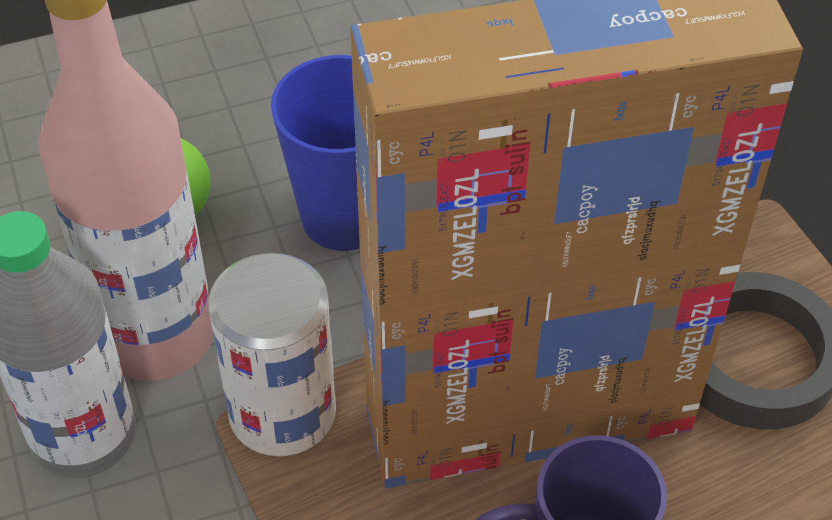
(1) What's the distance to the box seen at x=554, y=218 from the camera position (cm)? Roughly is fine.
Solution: 70cm
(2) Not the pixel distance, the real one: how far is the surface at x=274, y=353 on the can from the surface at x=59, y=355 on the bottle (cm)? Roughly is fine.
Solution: 11cm
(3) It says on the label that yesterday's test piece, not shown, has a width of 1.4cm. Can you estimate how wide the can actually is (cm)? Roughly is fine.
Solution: 6cm
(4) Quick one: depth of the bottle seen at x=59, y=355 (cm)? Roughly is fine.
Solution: 78cm
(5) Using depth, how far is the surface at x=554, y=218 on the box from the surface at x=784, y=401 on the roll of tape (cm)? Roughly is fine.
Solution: 26cm
